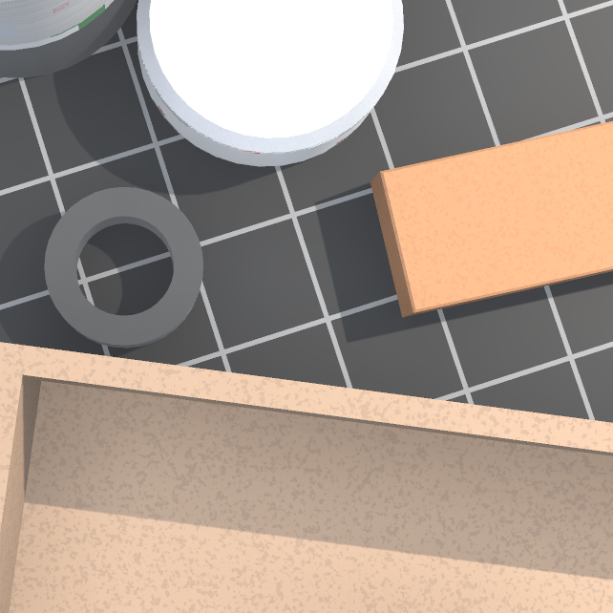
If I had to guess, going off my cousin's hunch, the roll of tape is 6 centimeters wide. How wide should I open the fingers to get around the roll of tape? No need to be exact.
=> about 5 centimeters
